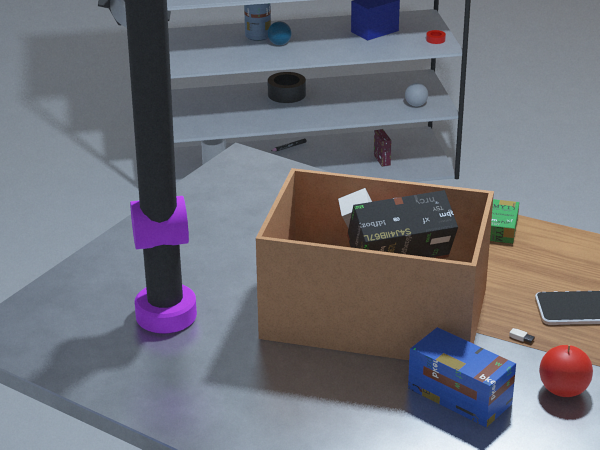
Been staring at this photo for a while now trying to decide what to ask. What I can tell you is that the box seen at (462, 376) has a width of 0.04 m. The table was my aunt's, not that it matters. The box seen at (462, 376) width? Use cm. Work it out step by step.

Actual size: about 4.0 cm (from the question)
Answer: 4.0 cm
